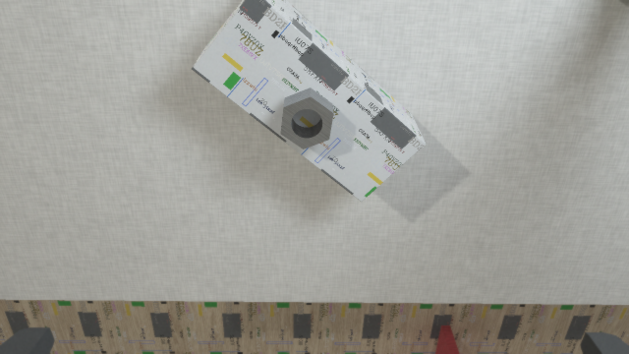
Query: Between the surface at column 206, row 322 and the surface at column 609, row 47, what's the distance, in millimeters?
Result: 1545 mm.
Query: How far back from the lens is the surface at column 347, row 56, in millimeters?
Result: 433 mm.
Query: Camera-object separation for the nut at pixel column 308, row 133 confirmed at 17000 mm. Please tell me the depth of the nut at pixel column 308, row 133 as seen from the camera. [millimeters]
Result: It looks closer to 390 mm, so I'd double-check that 17000 mm.
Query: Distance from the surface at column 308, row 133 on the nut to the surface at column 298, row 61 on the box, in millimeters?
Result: 56 mm.
